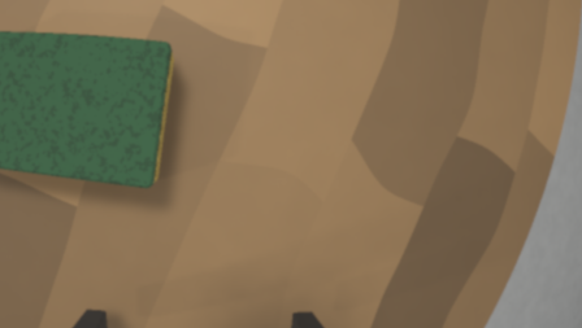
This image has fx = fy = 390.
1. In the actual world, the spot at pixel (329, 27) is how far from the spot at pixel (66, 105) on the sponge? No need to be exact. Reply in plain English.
~12 centimetres
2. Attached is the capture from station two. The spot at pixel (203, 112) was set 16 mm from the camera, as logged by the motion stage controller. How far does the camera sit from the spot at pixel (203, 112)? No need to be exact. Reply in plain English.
About 16 centimetres, going by the photo. Is 16 mm a typo?
